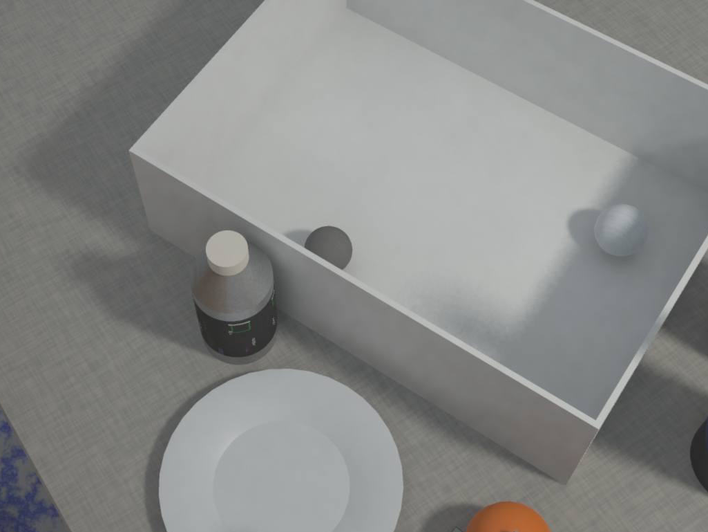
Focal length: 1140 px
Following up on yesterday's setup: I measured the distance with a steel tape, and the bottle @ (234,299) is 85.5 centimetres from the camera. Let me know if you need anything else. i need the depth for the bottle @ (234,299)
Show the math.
Distance ≈ 85.5 cm, as given
No estimate is needed, so the answer is 85.5 cm.
